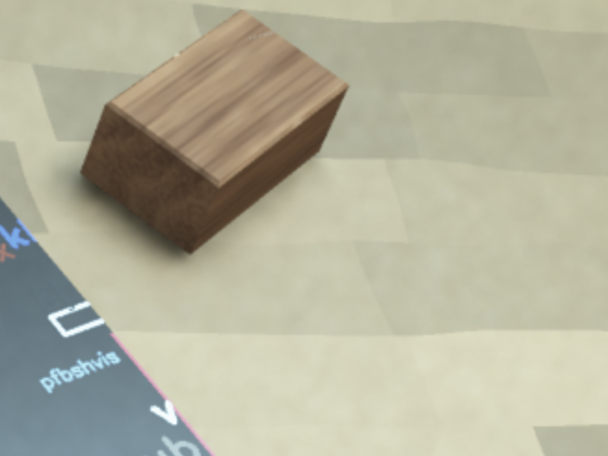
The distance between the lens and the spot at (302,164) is 15.7 inches.
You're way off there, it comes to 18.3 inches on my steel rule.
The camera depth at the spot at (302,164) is 18.3 inches.
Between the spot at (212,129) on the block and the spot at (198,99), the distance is 0.3 inches.
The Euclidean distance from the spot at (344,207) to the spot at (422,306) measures 1 inch.
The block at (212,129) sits 17.2 inches from the camera.
